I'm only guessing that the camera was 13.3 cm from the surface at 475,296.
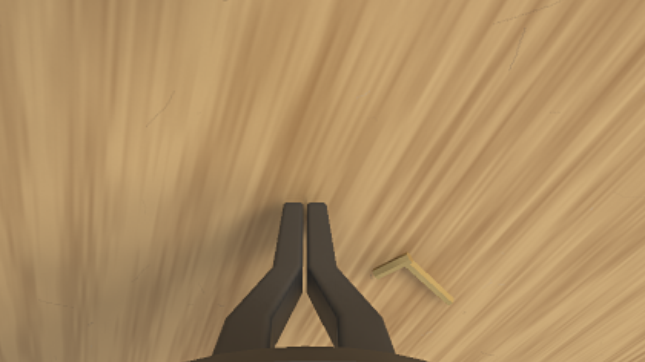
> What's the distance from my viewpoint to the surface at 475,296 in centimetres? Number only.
17.5
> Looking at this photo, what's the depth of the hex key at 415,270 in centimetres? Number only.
15.5
